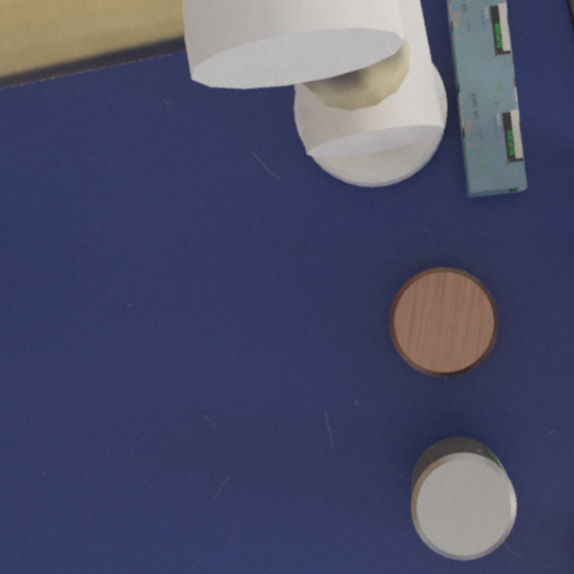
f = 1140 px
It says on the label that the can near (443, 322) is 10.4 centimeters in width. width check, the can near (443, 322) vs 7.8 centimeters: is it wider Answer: yes
